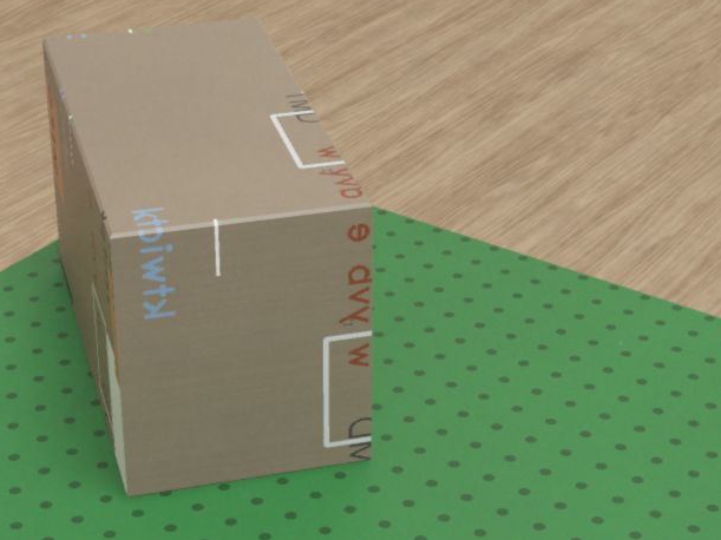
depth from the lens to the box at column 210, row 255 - 45.3 cm
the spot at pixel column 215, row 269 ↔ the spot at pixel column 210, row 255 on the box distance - 0.4 cm
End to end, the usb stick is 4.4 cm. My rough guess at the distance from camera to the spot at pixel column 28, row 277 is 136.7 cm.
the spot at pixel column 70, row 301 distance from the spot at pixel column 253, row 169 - 11.4 cm
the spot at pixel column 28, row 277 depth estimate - 57.7 cm
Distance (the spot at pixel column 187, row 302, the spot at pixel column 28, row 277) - 13.3 cm
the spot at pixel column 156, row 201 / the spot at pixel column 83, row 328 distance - 9 cm
